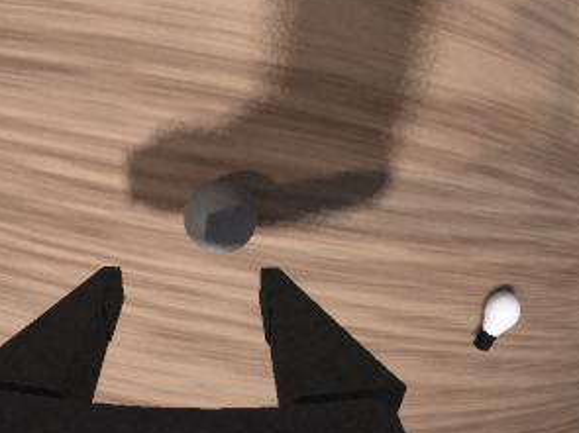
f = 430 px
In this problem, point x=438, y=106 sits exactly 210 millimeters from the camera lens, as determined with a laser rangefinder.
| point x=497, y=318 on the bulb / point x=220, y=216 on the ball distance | 189 millimeters. |
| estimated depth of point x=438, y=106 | 210 millimeters. |
